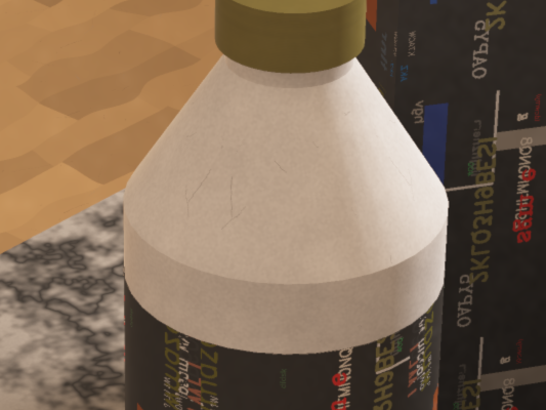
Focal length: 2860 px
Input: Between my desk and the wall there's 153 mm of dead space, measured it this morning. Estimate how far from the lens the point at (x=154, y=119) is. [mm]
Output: Around 2545 mm
